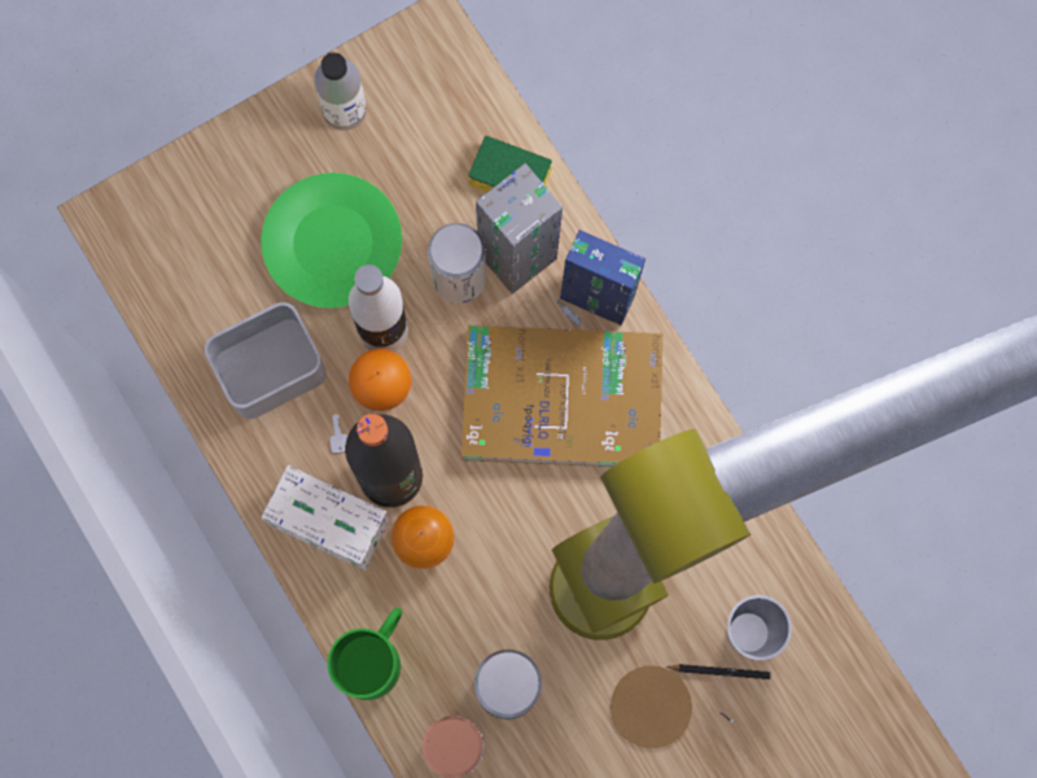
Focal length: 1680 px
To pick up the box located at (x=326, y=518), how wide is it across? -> roughly 0.07 m
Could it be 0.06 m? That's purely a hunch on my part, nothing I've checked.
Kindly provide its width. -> roughly 0.07 m
